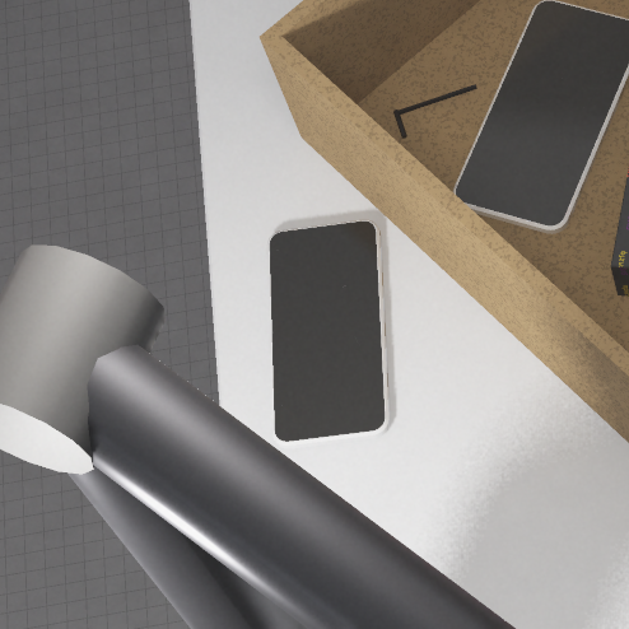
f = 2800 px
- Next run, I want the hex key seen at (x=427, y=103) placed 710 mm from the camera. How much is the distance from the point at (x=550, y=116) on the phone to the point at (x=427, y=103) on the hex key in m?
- 0.08 meters or so.
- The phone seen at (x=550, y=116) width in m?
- That'd be about 0.08 meters.
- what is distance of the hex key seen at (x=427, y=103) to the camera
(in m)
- It's roughly 1.76 meters from the lens.
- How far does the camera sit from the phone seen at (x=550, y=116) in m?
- It's roughly 1.73 meters from the lens.
